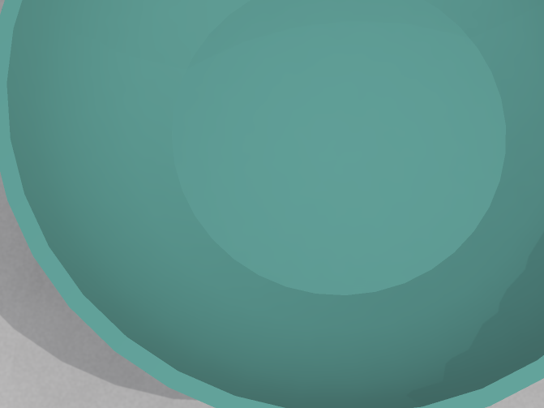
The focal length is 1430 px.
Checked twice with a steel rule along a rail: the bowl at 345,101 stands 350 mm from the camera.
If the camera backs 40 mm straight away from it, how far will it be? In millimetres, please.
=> 390 mm
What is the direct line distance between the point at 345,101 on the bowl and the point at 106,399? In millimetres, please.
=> 92 mm
